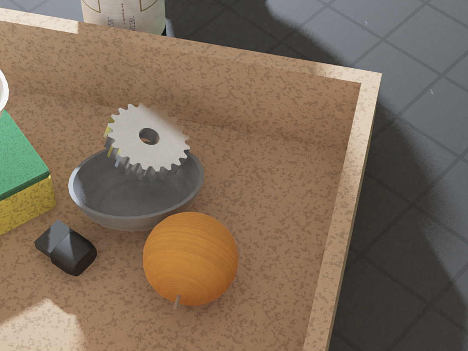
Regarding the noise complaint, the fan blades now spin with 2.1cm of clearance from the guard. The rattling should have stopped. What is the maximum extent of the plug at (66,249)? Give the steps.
Depth ≈ 67.5 cm
Opposite edges: (46, 229), (87, 267)
Span in the image = √((87 - 46)² + (267 - 229)²) = 56 px
Focal length ≈ 1030 px
True span = depth × span in the image / focal length = 67.5 × 56 / 1030 = 3.7 cm
